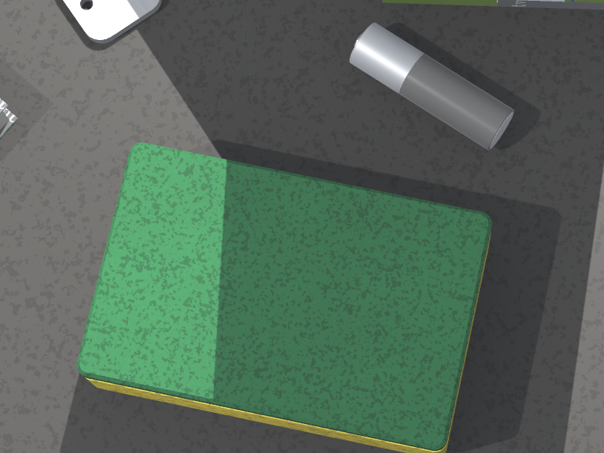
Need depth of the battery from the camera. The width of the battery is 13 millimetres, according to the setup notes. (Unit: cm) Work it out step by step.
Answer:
Real span ≈ 1.3 cm (given)
Opposite edges: (417, 105), (442, 65)
Span in pixels = sqrt((442 - 417)^2 + (105 - 65)^2) = 47 px
Focal length ≈ 2140 px
Distance from the camera = focal length * real span / span in pixels = 2140 * 1.3 / 47 = 59.2 cm
